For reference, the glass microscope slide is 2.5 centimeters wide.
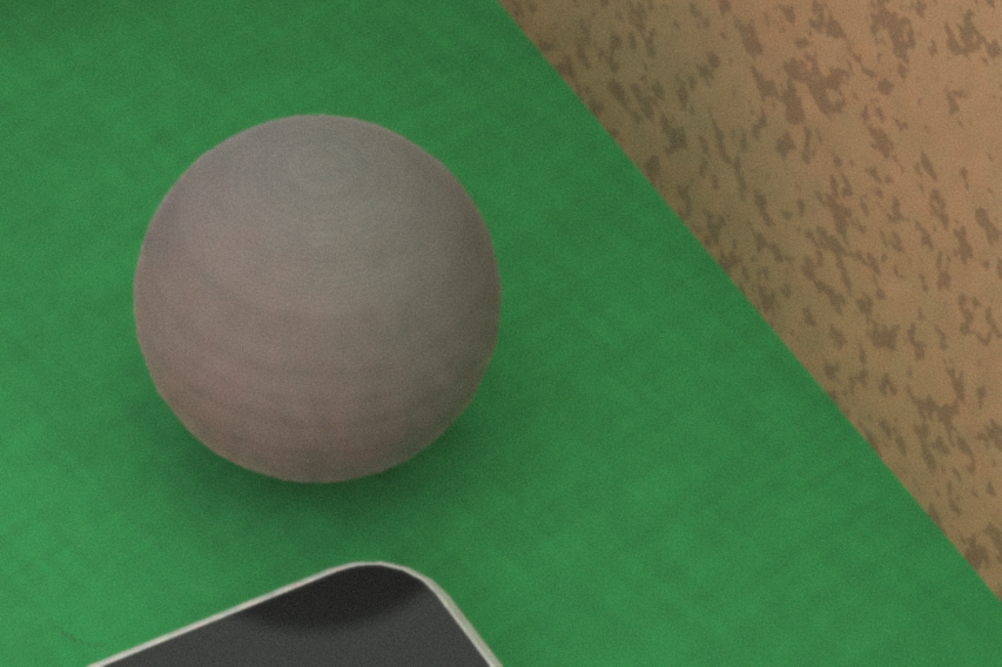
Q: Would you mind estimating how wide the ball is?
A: About 4.2 centimeters across.
